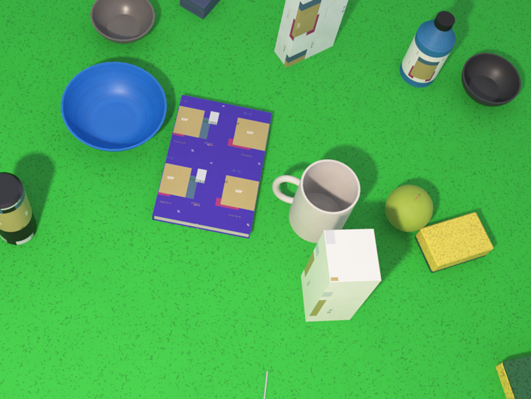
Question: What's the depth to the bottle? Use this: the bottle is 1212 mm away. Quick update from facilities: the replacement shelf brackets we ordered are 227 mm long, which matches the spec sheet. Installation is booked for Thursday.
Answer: 1212 mm

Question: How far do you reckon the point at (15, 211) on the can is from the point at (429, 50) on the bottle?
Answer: roughly 677 mm

